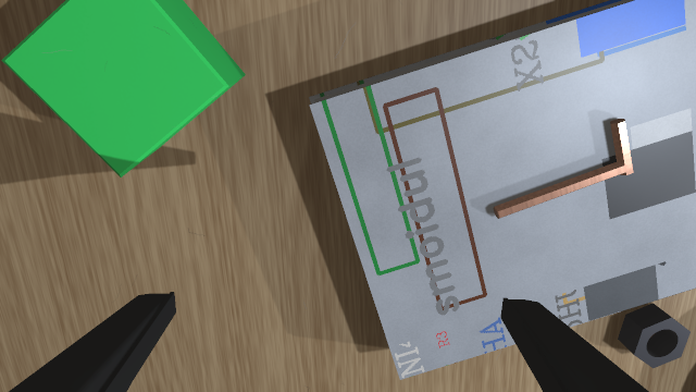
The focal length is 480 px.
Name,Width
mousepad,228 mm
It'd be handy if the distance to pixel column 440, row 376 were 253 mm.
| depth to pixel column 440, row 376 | 249 mm |
